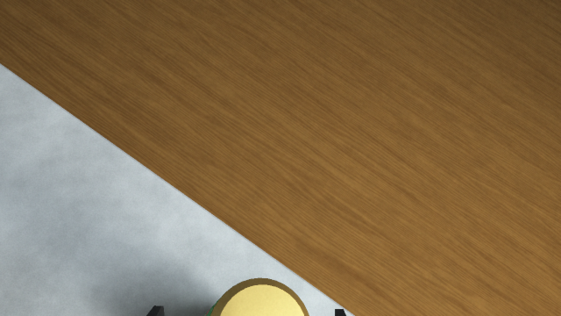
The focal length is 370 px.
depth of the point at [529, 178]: 158.3 cm
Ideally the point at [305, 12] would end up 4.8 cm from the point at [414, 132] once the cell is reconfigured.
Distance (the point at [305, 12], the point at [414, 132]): 73.1 cm
